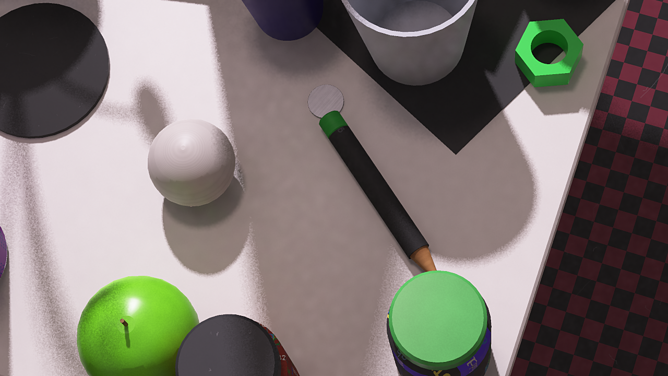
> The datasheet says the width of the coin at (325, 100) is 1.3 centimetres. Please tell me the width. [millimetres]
13 millimetres
